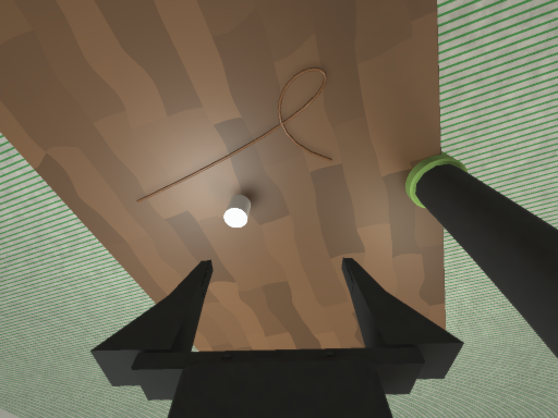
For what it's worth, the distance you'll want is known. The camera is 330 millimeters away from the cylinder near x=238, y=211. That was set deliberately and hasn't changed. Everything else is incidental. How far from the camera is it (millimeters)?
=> 330 millimeters
